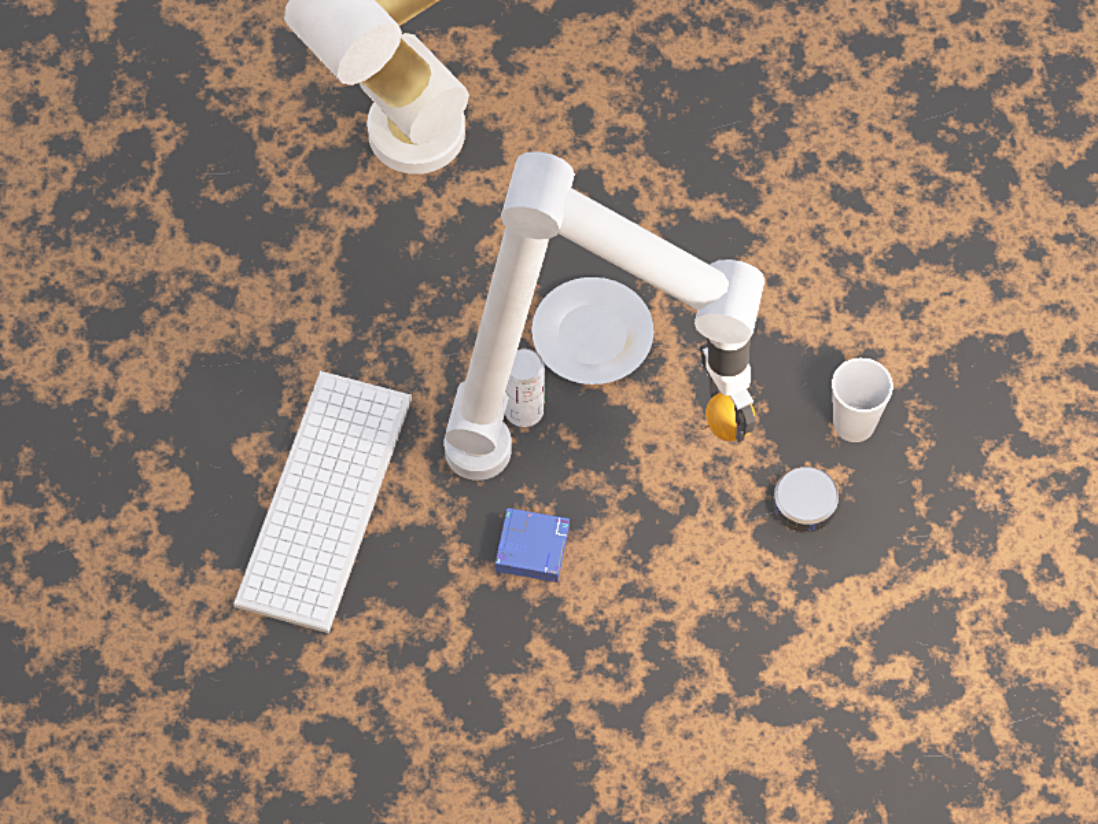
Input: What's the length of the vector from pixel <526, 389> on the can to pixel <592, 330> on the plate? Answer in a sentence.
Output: The distance from pixel <526, 389> on the can to pixel <592, 330> on the plate is 0.21 m.
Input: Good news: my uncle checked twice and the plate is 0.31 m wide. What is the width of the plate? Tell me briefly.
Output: Edge to edge, the plate spans 0.31 m.
